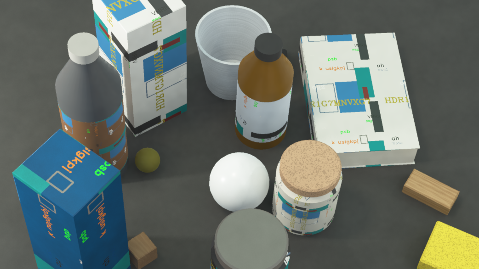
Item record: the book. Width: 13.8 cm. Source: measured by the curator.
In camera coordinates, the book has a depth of 141 cm.
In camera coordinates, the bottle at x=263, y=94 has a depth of 129.6 cm.
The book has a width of 13.8 cm.
